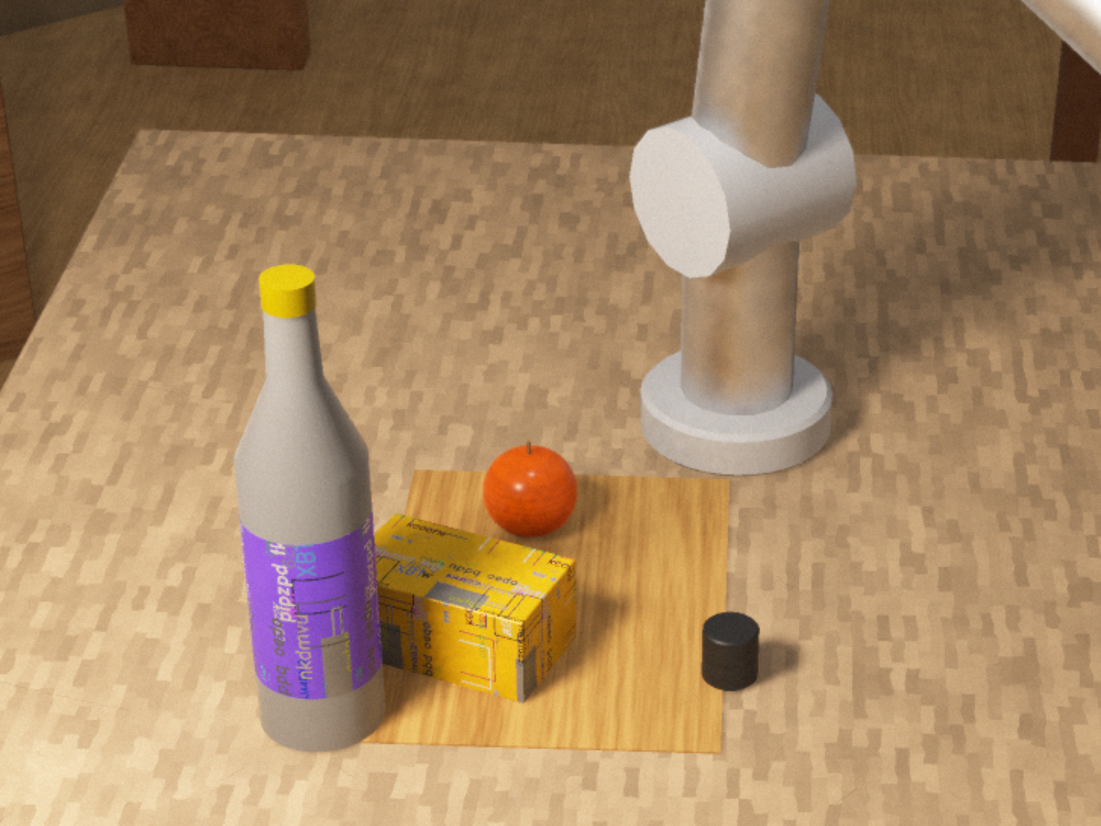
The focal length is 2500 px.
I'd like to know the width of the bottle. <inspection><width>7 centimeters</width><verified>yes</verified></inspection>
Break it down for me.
Actual size ≈ 7.0 cm (your figure)
So the width is 7.0 cm.
